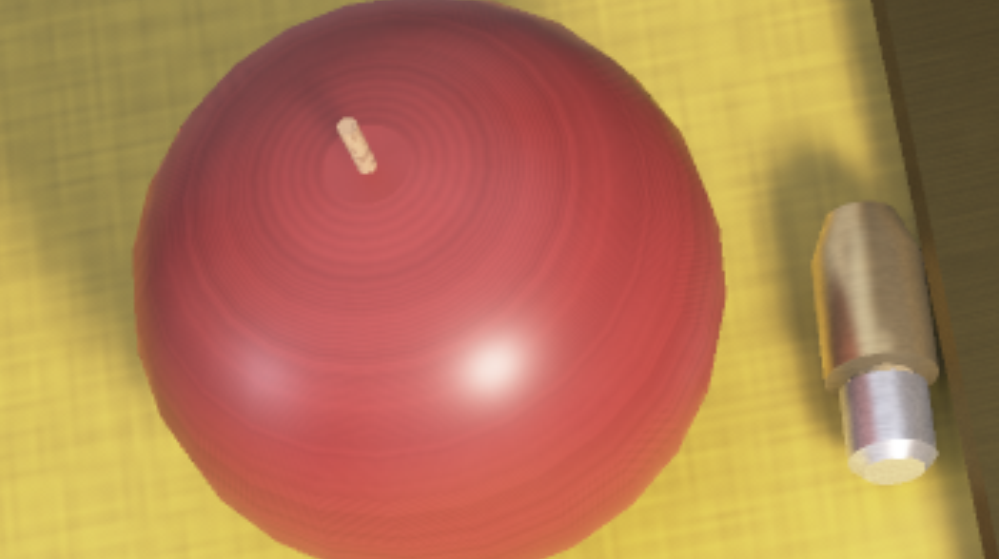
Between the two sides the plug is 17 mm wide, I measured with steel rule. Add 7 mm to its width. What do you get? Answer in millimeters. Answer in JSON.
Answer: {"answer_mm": 24}
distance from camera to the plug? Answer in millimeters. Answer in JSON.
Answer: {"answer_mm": 707}
